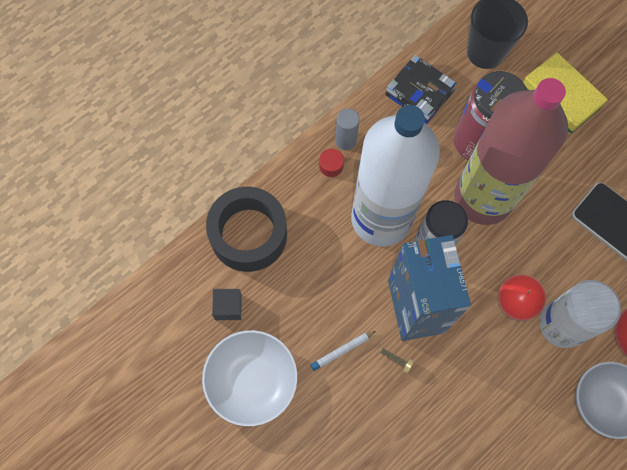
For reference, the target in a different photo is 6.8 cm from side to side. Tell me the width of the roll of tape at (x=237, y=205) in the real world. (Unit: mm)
109 millimetres
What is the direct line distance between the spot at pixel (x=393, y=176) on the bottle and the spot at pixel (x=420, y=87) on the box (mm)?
324 millimetres
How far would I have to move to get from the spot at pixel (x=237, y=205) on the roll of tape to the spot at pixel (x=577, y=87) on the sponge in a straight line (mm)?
536 millimetres
